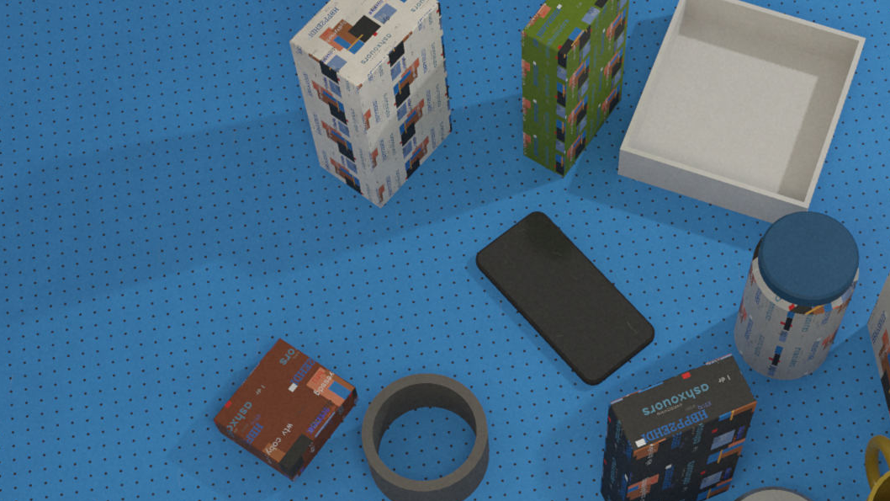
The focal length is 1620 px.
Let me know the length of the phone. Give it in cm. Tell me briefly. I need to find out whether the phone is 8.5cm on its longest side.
It measures roughly 14.5 centimetres.

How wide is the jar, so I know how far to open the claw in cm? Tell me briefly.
Something like 7.2 centimetres.

